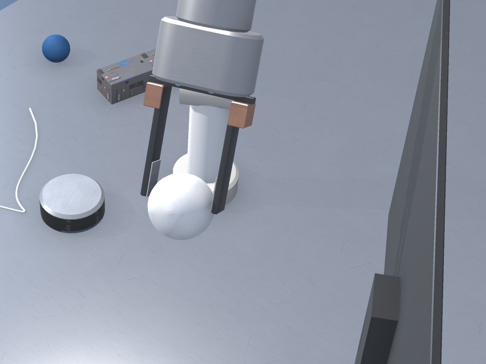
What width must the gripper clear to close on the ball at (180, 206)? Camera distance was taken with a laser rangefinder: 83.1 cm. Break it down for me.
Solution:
Distance from the camera: about 83.1 cm (your figure)
Edges: (147, 208), (210, 204)
Size in pixels = sqrt((210 - 147)^2 + (208 - 204)^2) = 63 px
Focal length: about 1130 px
Real size = distance from the camera * size in pixels / focal length = 83.1 * 63 / 1130 = 4.6 cm
